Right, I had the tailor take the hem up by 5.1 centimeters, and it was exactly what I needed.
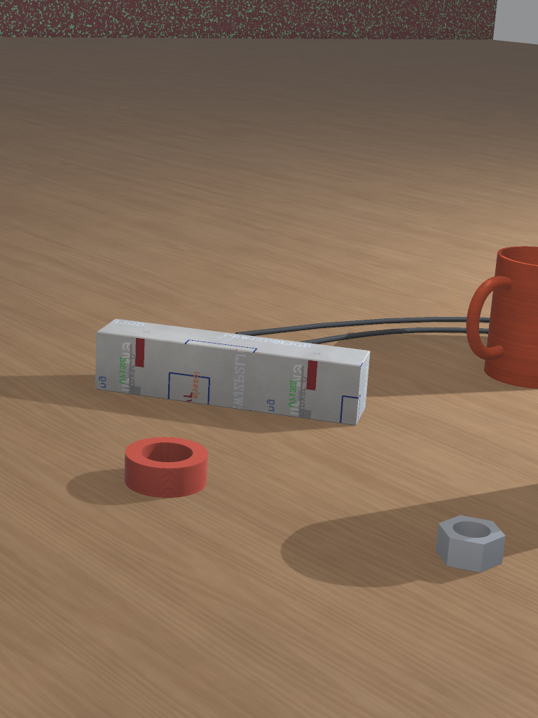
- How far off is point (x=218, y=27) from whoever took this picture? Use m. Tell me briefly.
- 5.082m, roughly.
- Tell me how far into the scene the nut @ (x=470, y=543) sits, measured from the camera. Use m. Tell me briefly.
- 0.669m.
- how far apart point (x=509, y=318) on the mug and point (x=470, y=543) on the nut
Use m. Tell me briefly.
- 0.341m
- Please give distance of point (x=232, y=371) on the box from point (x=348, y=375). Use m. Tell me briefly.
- It's about 0.084m.
